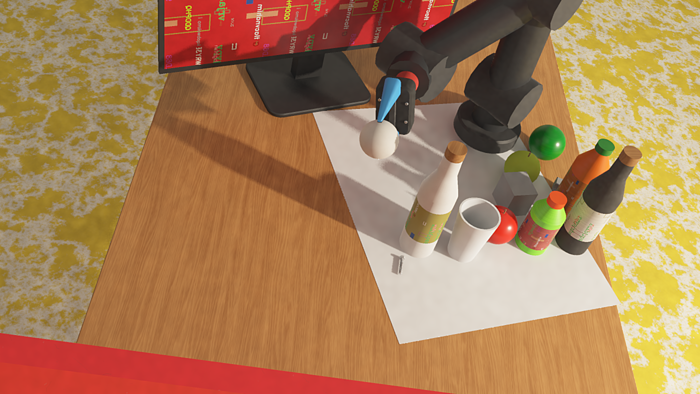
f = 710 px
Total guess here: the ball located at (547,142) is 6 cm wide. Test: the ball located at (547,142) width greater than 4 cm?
yes
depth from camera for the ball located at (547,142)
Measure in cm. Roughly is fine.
136 cm
